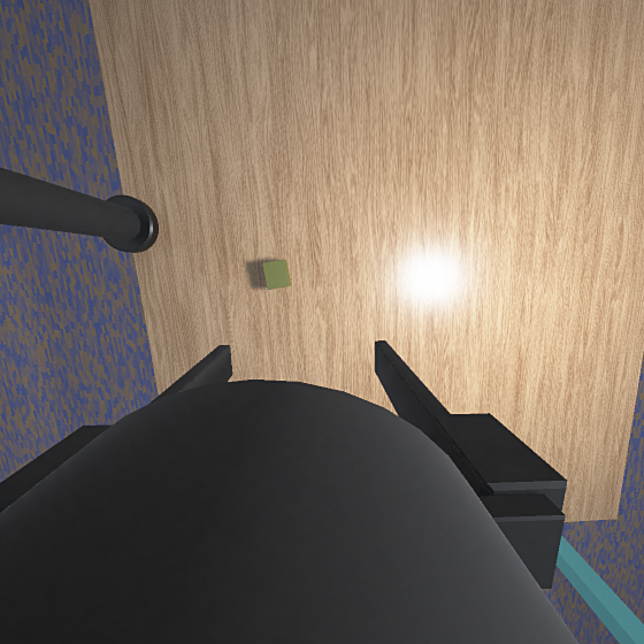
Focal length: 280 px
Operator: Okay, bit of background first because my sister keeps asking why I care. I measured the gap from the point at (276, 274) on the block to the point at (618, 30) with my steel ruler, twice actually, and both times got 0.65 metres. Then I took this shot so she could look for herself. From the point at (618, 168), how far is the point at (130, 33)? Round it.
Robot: 0.81 metres
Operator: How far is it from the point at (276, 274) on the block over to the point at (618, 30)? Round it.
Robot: 0.65 metres
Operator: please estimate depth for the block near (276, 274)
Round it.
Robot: 0.45 metres
